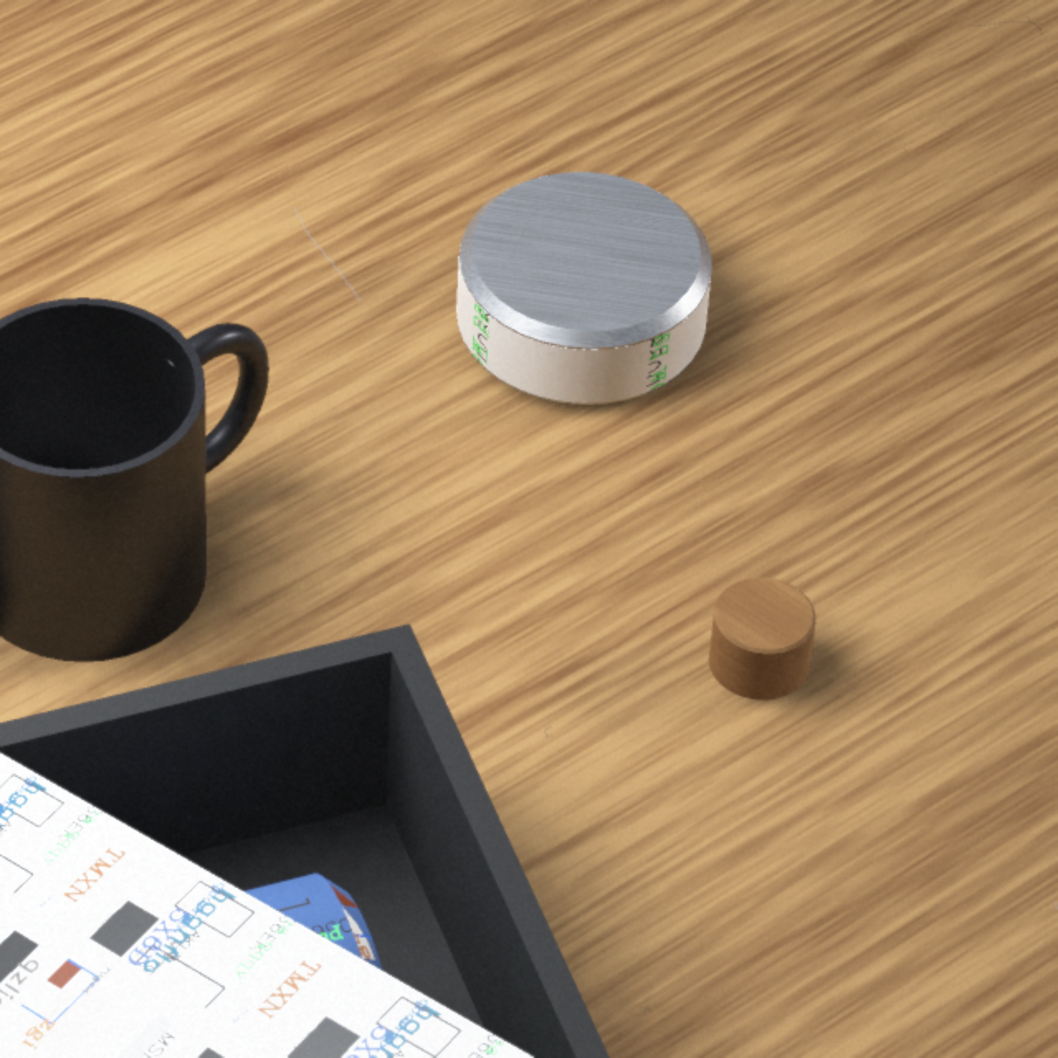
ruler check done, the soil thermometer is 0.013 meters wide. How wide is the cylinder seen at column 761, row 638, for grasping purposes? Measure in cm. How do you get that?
Depth ≈ 144.8 cm
Edges: (711, 632), (813, 645)
Size in the image = √((813 - 711)² + (645 - 632)²) = 103 px
Focal length ≈ 4610 px
Physical size = depth · size in the image / focal length = 144.8 · 103 / 4610 = 3.2 cm
